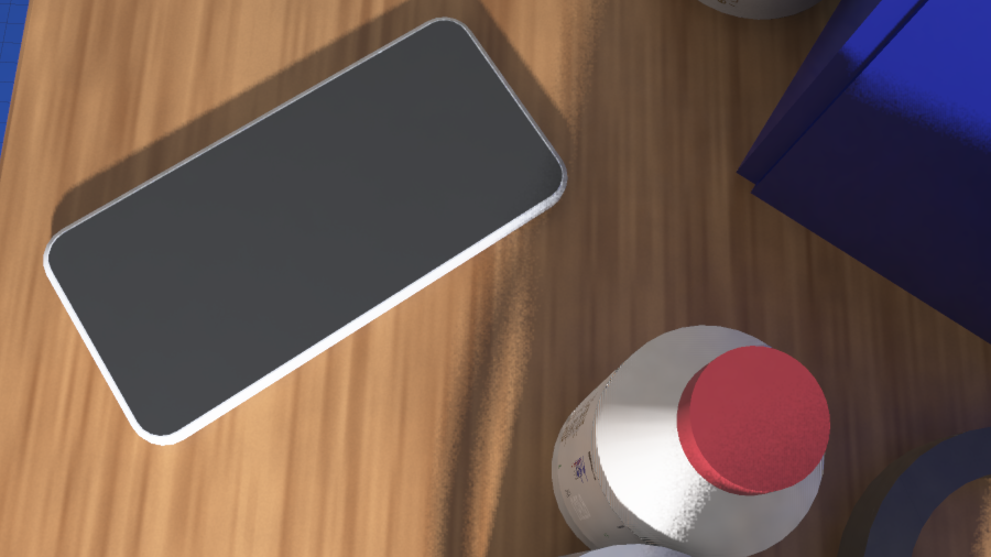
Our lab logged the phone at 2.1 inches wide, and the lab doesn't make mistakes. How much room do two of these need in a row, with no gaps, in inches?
Going by the figure you gave, it's 4.2 inches.
